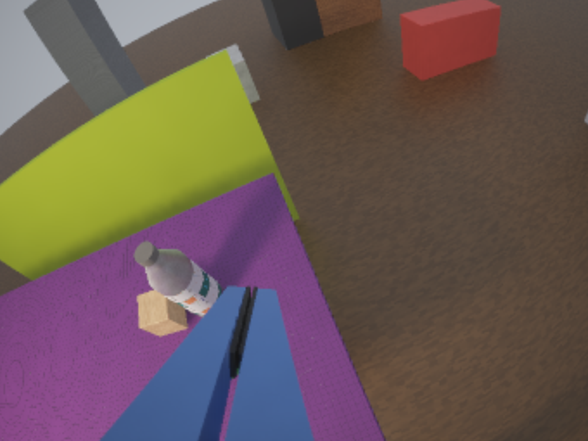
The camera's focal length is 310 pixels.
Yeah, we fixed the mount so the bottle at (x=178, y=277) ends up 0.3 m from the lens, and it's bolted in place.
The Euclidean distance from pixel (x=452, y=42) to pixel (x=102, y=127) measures 1.37 m.
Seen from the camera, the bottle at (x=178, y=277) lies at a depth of 0.3 m.
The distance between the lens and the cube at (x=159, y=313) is 0.34 m.
